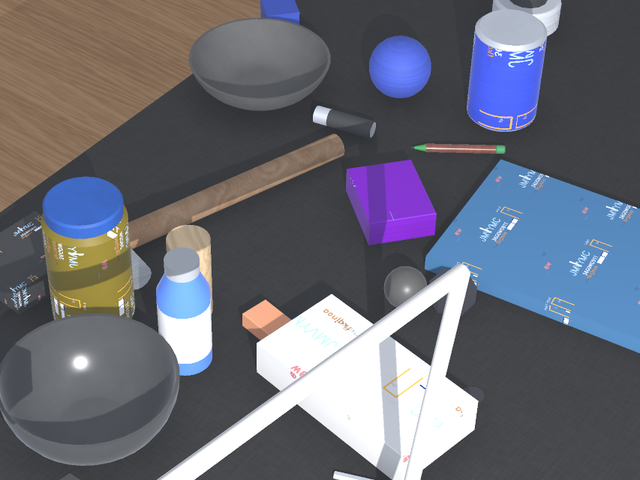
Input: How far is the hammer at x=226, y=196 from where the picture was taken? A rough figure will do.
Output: approx. 151 centimetres
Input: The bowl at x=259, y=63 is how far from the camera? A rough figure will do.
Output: approx. 170 centimetres
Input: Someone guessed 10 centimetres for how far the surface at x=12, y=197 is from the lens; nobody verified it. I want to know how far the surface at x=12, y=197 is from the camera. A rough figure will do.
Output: approx. 262 centimetres
